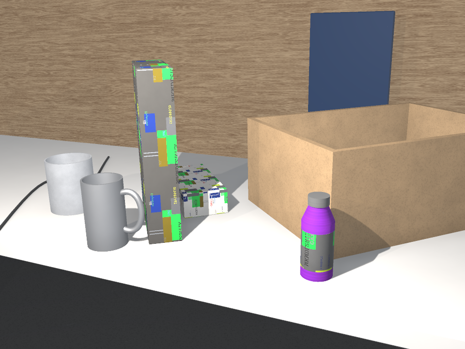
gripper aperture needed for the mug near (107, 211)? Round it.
Roughly 10 cm.
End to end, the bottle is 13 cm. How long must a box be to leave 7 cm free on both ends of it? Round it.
27 cm.
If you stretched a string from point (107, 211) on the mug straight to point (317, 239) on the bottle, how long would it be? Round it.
Roughly 34 cm.
